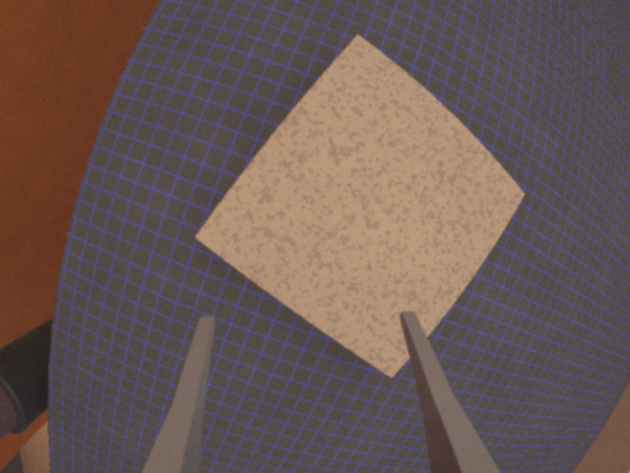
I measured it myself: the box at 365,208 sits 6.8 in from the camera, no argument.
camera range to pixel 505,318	8.8 in.
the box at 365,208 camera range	6.8 in.
